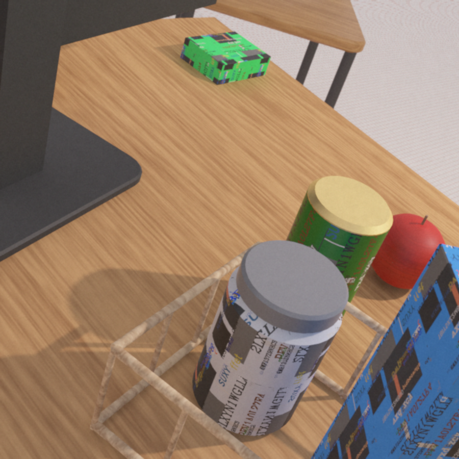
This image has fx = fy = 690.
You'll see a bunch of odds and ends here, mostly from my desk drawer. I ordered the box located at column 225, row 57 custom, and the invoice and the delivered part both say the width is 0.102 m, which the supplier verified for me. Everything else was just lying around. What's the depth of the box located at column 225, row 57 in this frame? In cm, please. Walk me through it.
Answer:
Physical span = 10.2 cm (given)
Edge pixels: (188, 62), (266, 53)
Span in pixels = √((266 - 188)² + (62 - 53)²) = 79 px
Depth = focal length × physical span / span in pixels = 690 × 10.2 / 79 = 89.1 cm
